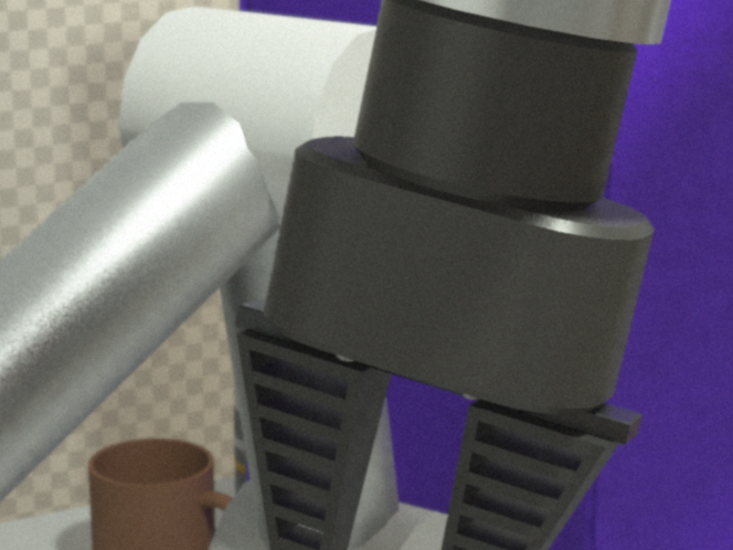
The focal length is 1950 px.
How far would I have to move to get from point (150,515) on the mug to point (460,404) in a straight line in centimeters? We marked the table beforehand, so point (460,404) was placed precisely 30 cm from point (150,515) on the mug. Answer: 30 cm.
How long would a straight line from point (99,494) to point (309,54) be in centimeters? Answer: 61 cm.
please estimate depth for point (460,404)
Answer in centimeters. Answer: 103 cm.
